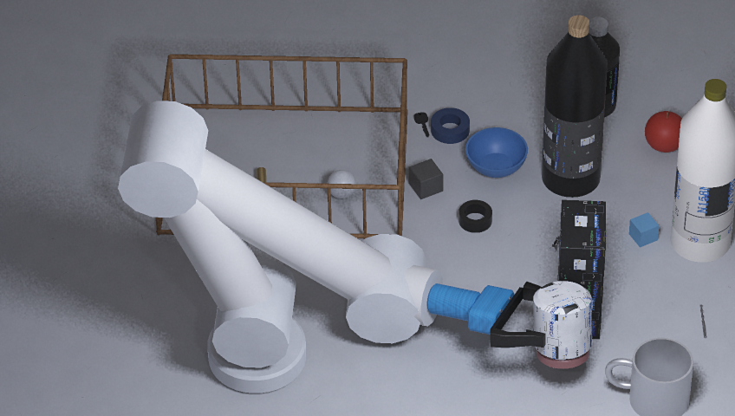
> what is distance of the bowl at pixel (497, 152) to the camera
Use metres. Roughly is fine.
around 4.4 m
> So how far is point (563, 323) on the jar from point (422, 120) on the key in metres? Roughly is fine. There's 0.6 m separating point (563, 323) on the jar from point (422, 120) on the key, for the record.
0.6 m
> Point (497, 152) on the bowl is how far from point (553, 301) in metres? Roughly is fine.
around 0.5 m
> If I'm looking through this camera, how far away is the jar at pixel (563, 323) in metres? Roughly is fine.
around 4 m
